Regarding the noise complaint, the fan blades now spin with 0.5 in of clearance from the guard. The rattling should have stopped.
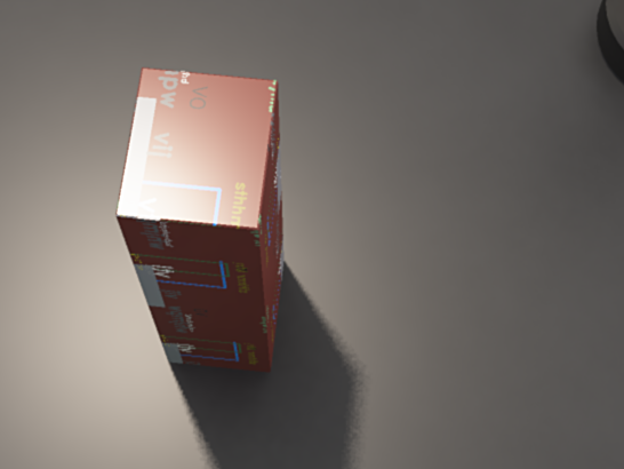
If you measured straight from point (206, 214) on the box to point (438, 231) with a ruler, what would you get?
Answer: 10.6 in
